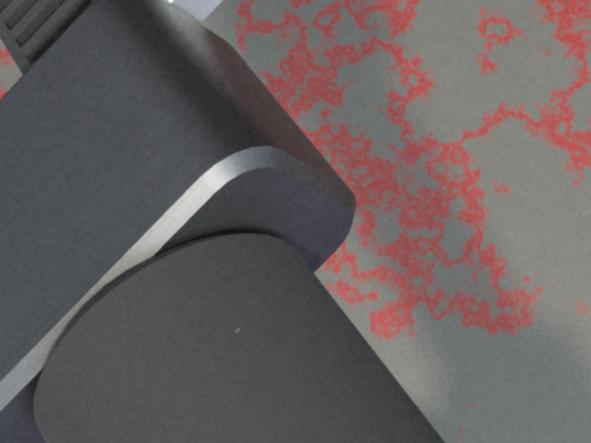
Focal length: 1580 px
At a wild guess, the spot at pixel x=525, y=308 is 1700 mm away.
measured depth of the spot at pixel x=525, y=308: 1485 mm
